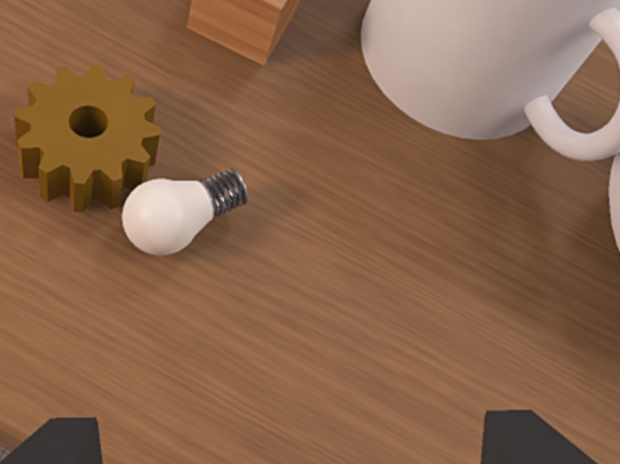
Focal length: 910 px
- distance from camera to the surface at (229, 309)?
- 30.7cm
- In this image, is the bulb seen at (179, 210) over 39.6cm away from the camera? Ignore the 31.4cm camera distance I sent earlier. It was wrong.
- no
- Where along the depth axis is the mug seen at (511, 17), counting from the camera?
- 30cm
